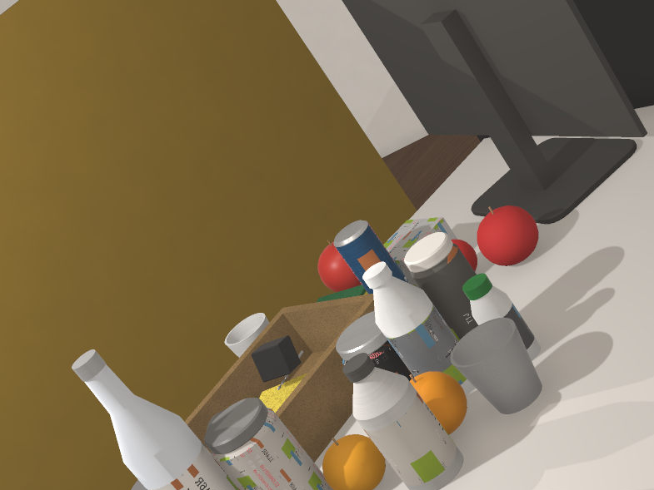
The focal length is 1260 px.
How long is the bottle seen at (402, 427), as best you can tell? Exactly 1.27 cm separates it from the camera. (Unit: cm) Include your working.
1.27 cm can't be right, so I'll go by the picture.
Distance from the camera ~ 126.8 cm
Opposite edges: (351, 357), (445, 485)
Size in the image = sqrt((445 - 351)**2 + (485 - 357)**2) = 159 px
True size = distance from the camera * size in the image / focal length = 126.8 * 159 / 1260 = 16.0 cm
